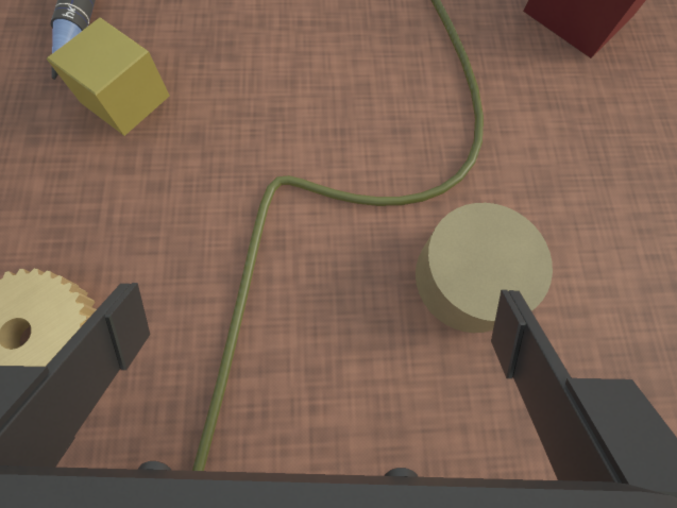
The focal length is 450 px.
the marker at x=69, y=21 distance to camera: 24.9 centimetres
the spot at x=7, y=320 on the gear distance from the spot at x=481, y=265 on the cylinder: 20.6 centimetres
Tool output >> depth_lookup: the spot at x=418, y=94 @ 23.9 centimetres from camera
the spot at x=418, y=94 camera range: 23.9 centimetres
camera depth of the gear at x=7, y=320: 17.8 centimetres
